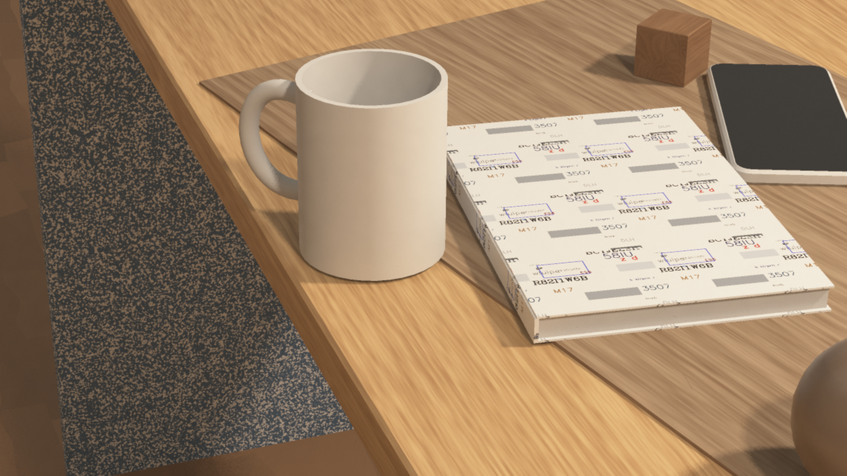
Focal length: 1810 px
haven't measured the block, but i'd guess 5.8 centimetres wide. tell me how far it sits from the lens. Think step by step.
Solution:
Actual size ≈ 4.5 cm
Edge pixels: (636, 40), (708, 55)
Size in the image = √((708 - 636)² + (55 - 40)²) = 74 px
Distance = focal length · actual size / size in the image = 1810 · 4.5 / 74 = 110.1 cm
